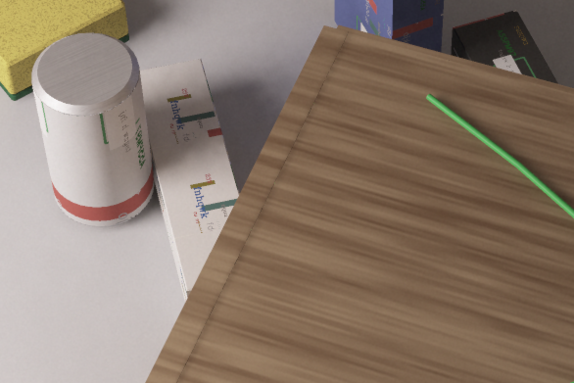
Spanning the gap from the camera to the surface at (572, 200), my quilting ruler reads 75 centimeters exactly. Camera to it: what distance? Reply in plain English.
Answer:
From what you told me, 75 centimeters.
